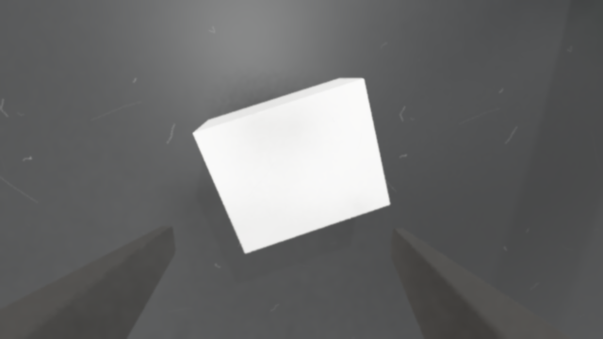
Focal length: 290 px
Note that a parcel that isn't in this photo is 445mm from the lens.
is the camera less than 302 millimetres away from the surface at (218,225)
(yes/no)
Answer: Yes.
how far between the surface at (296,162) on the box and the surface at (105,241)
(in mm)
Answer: Estimated: 182 millimetres.
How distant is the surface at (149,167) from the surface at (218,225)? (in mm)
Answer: My estimate is 73 millimetres.
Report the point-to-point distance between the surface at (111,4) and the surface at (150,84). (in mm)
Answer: They're about 53 millimetres apart.
